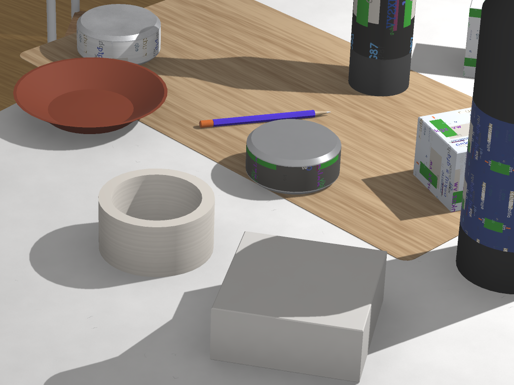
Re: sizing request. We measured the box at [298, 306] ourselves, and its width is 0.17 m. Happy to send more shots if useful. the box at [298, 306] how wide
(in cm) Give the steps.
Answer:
Real span ≈ 17.0 cm (from the question)
Answer: 17.0 cm
